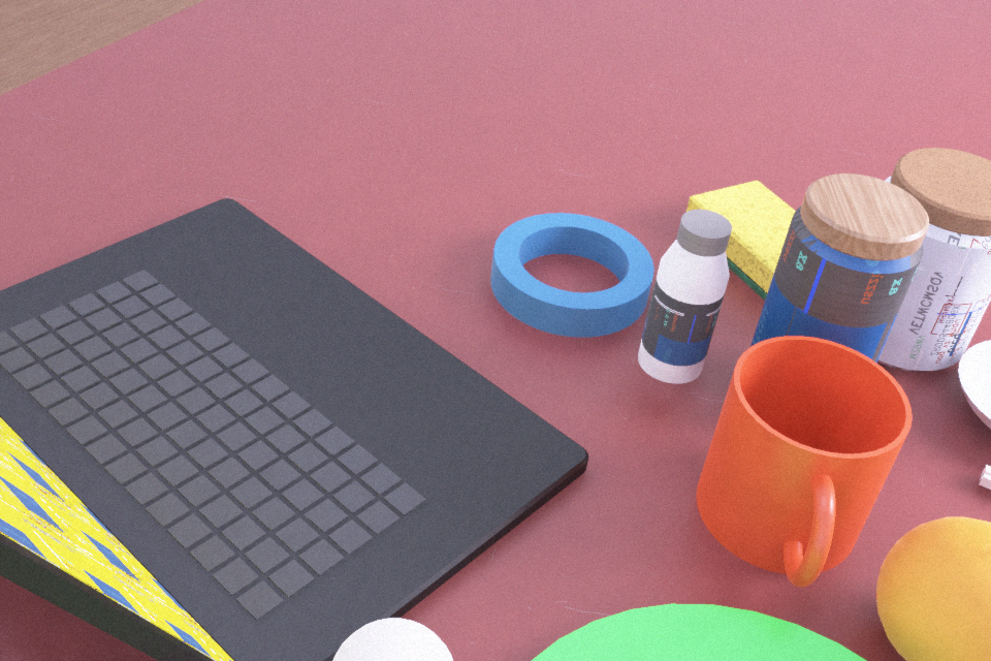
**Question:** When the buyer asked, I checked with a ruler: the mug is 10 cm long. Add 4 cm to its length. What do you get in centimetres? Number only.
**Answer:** 14

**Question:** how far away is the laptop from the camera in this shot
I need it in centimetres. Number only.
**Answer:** 46.9

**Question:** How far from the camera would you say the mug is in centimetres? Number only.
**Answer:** 42.3

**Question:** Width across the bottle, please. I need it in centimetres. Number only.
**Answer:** 3.2

